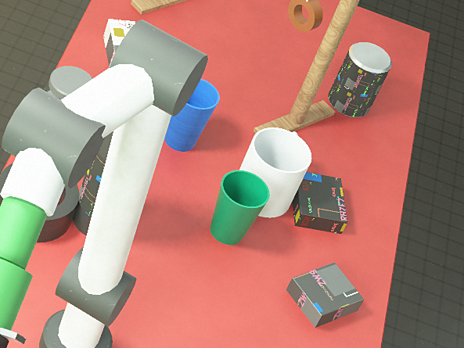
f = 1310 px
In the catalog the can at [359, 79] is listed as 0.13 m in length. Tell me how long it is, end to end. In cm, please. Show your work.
Actual size = 13.0 cm, as given
Answer: 13.0 cm
